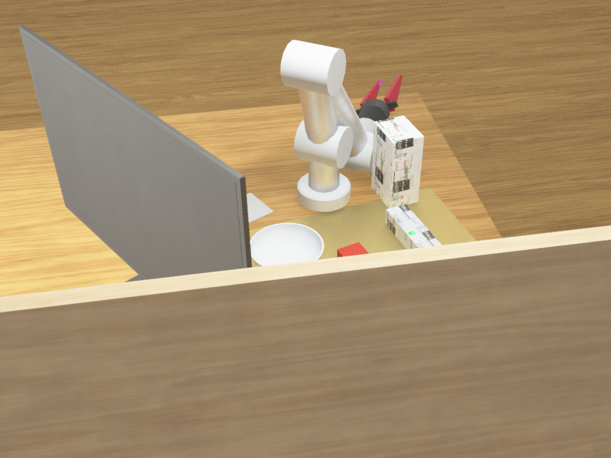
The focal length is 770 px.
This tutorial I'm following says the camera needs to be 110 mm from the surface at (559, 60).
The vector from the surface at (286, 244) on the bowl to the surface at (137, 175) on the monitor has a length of 428 mm.
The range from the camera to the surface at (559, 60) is 3860 mm.
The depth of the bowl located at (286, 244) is 1474 mm.
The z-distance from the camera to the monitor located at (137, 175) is 1115 mm.
